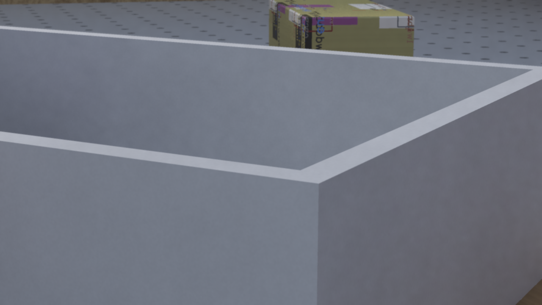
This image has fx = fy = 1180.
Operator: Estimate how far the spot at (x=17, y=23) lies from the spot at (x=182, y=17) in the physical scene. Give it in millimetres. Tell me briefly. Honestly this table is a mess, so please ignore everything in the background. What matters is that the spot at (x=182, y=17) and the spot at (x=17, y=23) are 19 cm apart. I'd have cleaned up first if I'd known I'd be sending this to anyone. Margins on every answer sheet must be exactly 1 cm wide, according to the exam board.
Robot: Straight line: 190 mm.
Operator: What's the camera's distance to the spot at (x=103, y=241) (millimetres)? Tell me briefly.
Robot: 291 mm.
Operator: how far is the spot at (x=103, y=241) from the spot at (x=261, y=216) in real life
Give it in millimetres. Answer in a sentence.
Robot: It comes to 46 mm.
